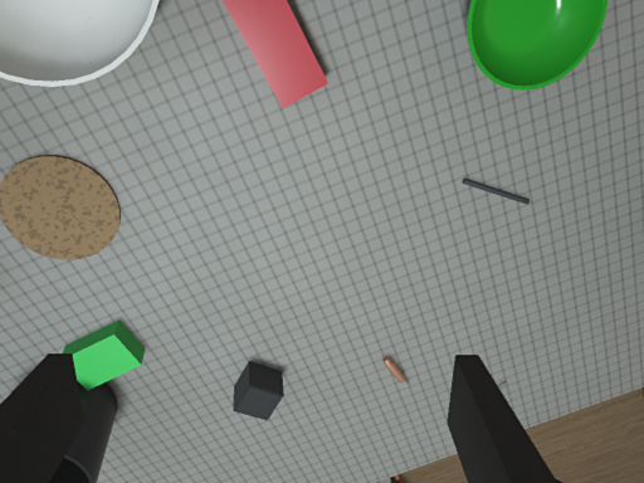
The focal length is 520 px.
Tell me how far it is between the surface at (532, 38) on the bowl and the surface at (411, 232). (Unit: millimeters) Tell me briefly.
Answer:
approx 170 millimetres
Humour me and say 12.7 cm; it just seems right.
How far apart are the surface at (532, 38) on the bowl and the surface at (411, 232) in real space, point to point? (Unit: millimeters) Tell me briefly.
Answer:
My estimate is 170 millimetres.
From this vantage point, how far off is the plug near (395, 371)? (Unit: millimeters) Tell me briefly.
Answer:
Close to 504 millimetres.
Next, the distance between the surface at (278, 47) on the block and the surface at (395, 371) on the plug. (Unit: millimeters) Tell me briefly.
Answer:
Around 316 millimetres.
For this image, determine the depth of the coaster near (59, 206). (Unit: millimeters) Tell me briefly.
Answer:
It's roughly 389 millimetres from the lens.
